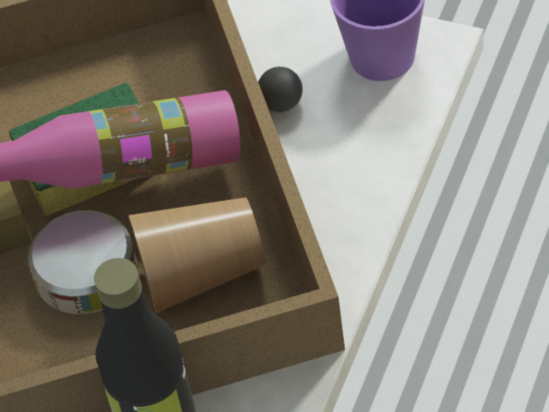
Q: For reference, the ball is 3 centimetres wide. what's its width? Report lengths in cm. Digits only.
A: 3
